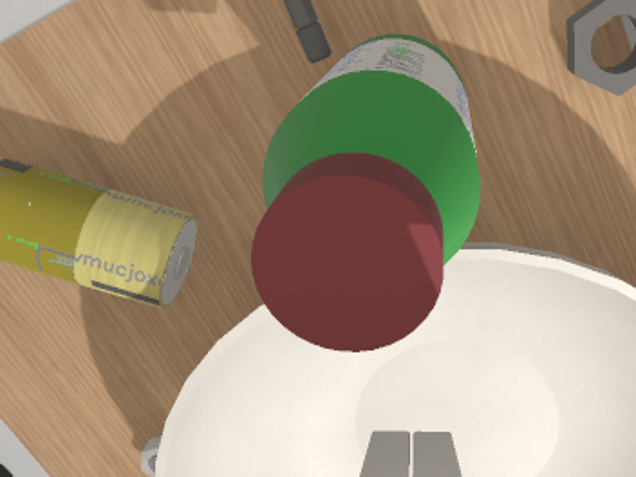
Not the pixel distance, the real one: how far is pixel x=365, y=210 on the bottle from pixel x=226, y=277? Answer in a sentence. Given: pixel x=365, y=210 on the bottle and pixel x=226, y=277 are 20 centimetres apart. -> Measured point to point, pixel x=365, y=210 on the bottle and pixel x=226, y=277 are 20 centimetres apart.
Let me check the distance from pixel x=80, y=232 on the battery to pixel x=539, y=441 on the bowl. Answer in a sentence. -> The vector from pixel x=80, y=232 on the battery to pixel x=539, y=441 on the bowl has a length of 22.4 centimetres.
